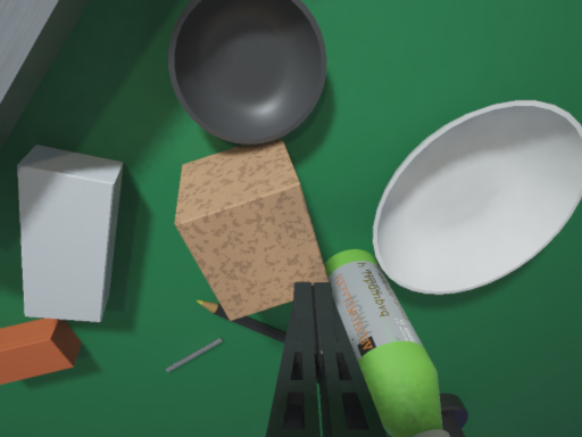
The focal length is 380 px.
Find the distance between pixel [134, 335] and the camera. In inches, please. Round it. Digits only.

13

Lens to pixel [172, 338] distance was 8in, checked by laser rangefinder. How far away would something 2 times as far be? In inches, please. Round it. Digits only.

16

